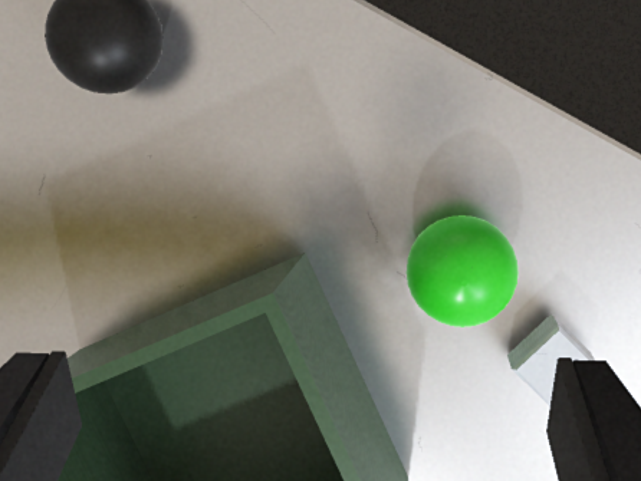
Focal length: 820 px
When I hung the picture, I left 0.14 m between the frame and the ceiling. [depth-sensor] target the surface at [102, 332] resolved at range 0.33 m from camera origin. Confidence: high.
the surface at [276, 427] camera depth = 0.324 m
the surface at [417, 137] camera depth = 0.301 m
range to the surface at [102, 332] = 0.33 m
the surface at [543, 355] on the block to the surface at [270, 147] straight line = 0.126 m
